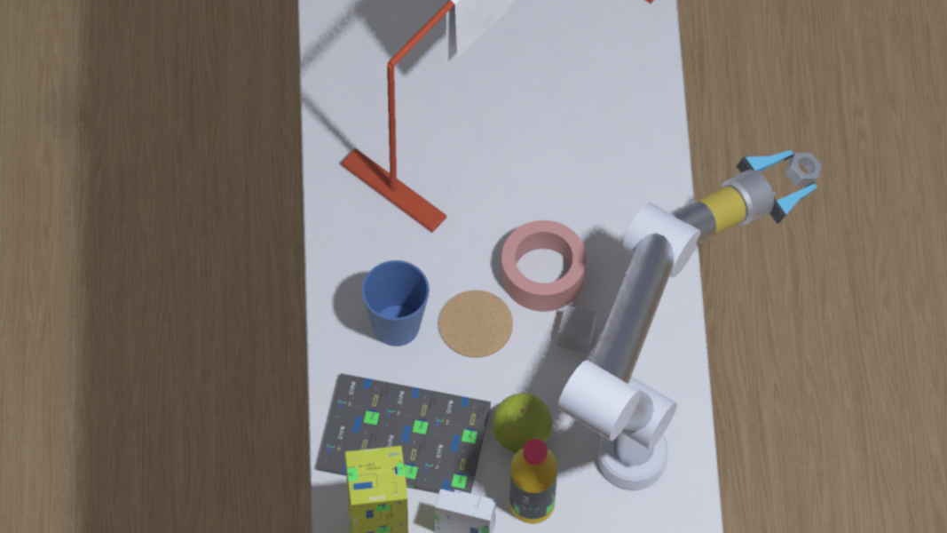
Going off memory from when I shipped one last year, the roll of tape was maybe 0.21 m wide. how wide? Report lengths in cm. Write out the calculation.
Distance from the camera: about 455.8 cm
Edges: (501, 266), (585, 266)
Apparent size = 585 - 501 = 84 px
Focal length: about 3480 px
Real size = distance from the camera * apparent size / focal length = 455.8 * 84 / 3480 = 11.0 cm
